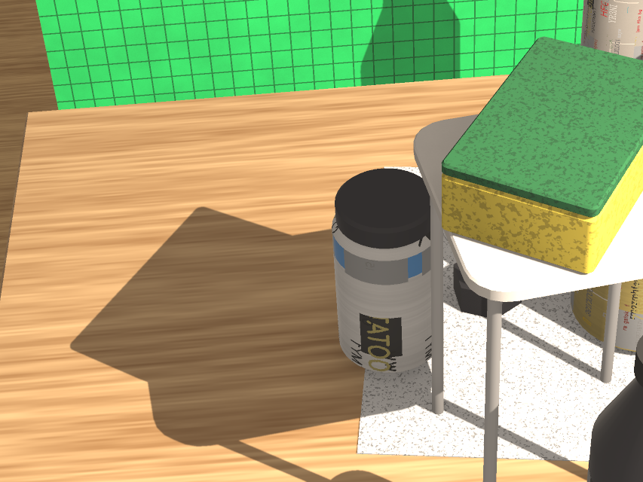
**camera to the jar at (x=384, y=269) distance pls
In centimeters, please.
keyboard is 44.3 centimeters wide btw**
84 cm

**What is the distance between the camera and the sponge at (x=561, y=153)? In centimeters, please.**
66.7 cm

